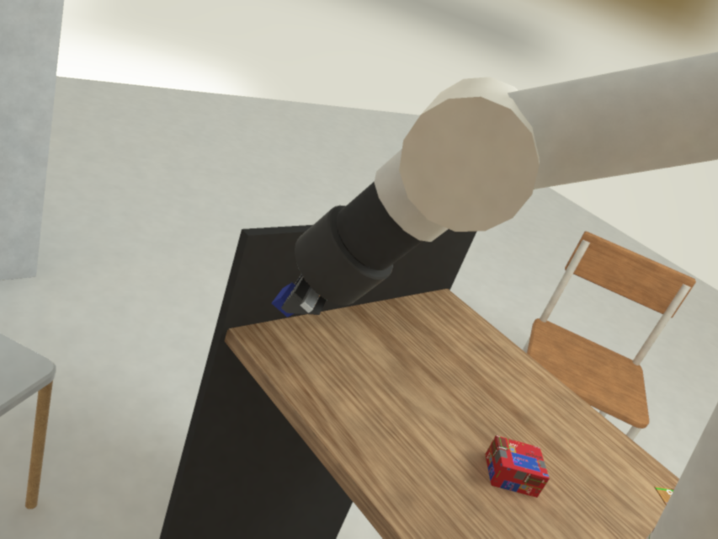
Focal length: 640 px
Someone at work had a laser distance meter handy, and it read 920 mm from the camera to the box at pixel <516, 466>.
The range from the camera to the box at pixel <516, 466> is 920 mm.
